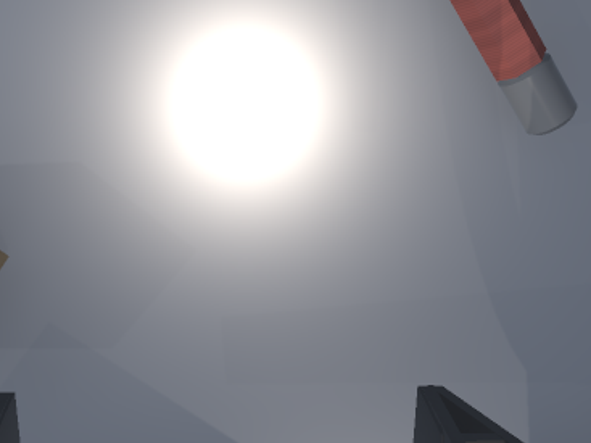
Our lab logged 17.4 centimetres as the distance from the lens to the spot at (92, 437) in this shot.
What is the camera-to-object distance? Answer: It's 17.4 centimetres, as stated.
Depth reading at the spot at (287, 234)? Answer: Depth: 16.1 centimetres.
